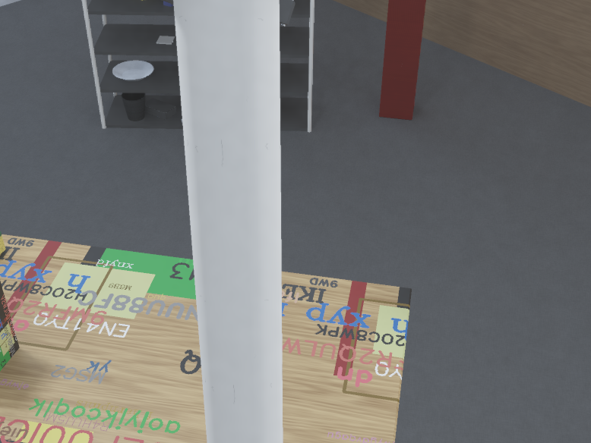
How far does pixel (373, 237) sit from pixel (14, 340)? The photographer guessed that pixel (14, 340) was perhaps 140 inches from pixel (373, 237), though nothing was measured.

about 63.4 inches

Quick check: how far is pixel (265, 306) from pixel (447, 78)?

about 115.2 inches

